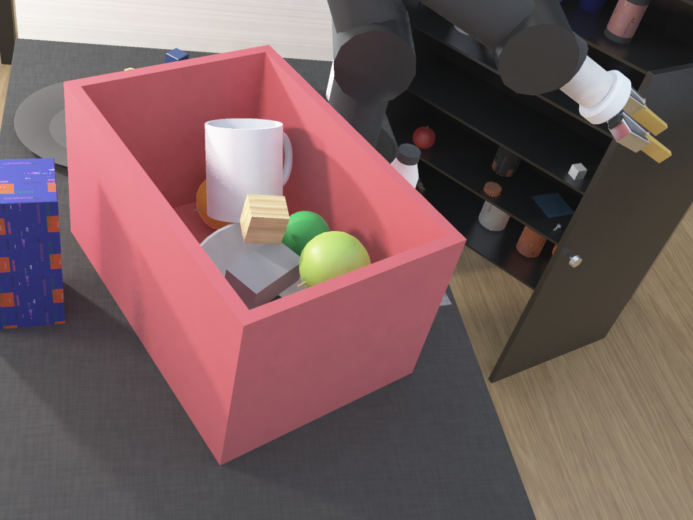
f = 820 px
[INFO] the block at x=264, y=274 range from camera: 33 in
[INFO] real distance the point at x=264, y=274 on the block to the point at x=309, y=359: 4 in
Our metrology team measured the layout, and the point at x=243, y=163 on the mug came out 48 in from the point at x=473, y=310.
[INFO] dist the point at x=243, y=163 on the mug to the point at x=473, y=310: 48 in
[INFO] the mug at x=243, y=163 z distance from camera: 33 in
